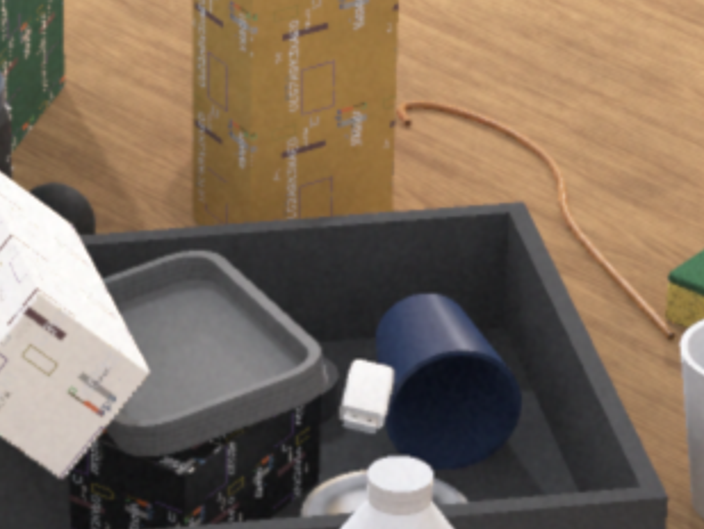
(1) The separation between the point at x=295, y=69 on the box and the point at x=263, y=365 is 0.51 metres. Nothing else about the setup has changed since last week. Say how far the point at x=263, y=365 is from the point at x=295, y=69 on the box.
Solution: 0.51 metres
